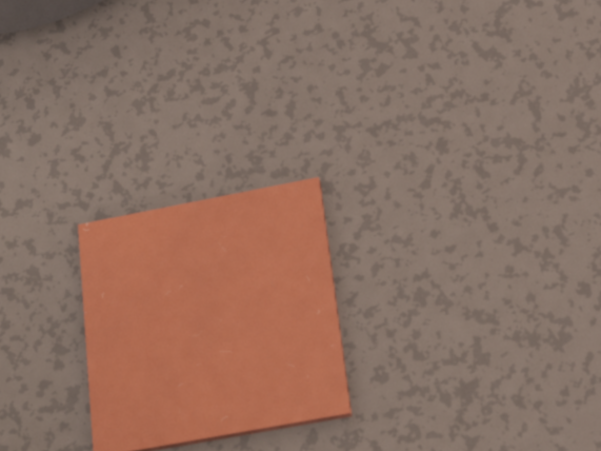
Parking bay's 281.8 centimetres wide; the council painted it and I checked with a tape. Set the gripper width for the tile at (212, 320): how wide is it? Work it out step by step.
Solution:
Distance from the camera ≈ 33.8 cm
Edge pixels: (86, 340), (335, 296)
Apparent size = √((335 − 86)² + (340 − 296)²) = 253 px
Focal length ≈ 1790 px
Real size = distance from the camera × apparent size / focal length = 33.8 × 253 / 1790 = 4.8 cm
